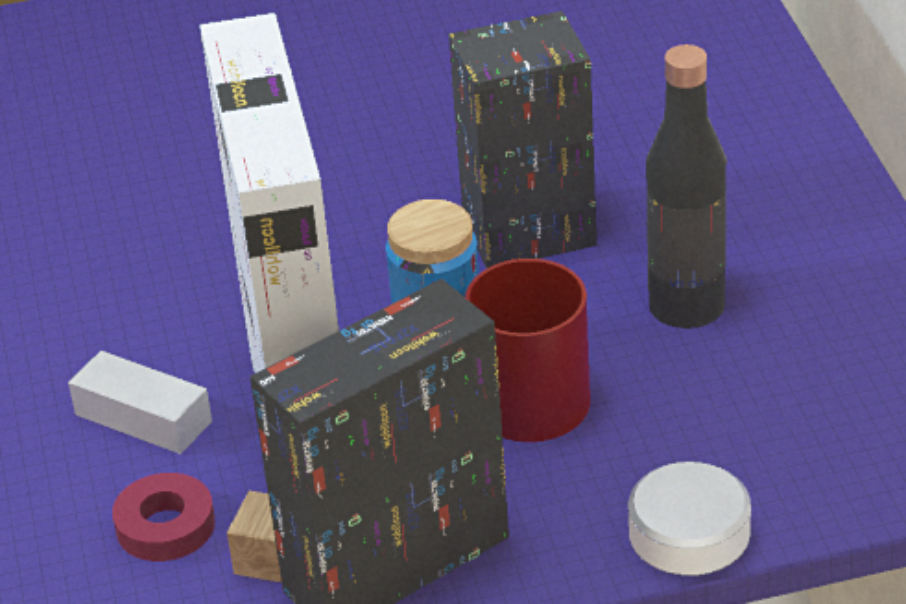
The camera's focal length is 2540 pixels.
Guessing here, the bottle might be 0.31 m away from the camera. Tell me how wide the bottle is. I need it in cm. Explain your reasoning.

Distance ≈ 188.0 cm
Edge pixels: (646, 186), (726, 186)
Size in pixels = 726 − 646 = 80 px
Real size = distance × size in pixels / focal length = 188.0 × 80 / 2540 = 5.9 cm
